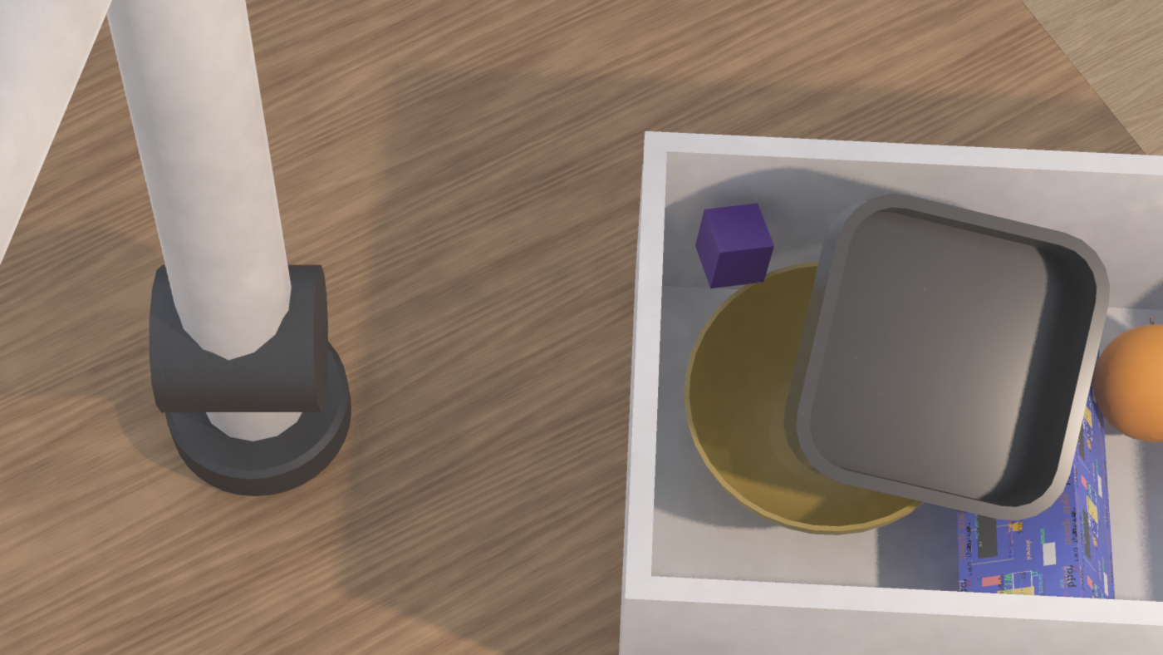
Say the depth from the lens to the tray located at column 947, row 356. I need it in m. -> 1.3
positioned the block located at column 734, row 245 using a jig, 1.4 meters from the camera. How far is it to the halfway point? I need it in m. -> 0.7
